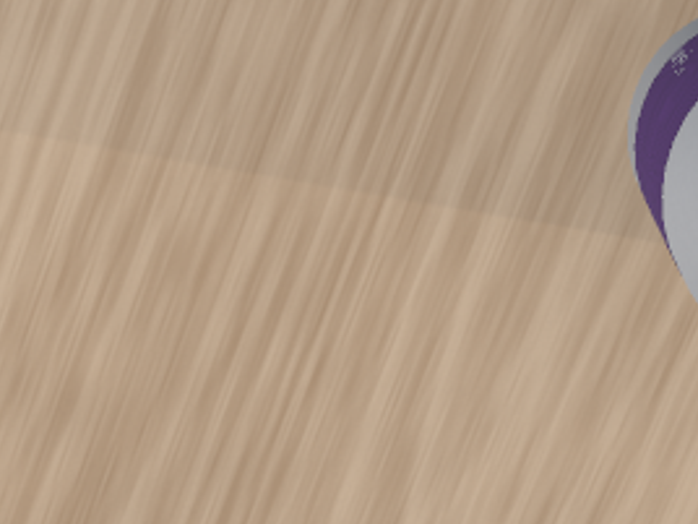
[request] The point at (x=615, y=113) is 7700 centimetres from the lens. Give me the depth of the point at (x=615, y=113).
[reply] About 27.7 centimetres, going by the photo. Is 7700 centimetres a typo?
